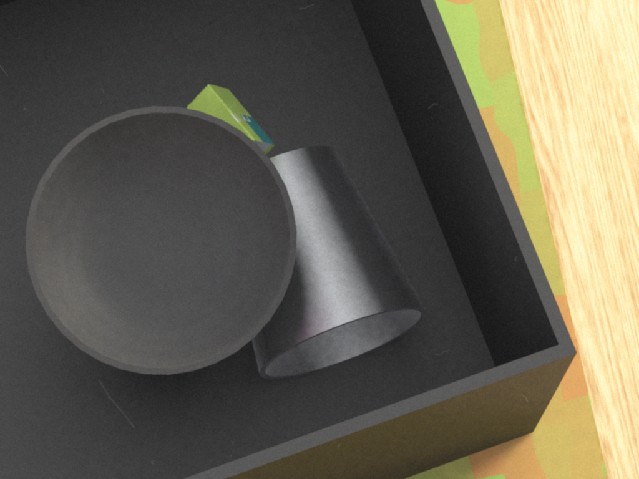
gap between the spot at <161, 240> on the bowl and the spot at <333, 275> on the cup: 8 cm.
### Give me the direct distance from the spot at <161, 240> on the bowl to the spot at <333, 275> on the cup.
Measured point to point, the spot at <161, 240> on the bowl and the spot at <333, 275> on the cup are 8 cm apart.

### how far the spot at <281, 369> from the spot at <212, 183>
The spot at <281, 369> and the spot at <212, 183> are 10 cm apart.

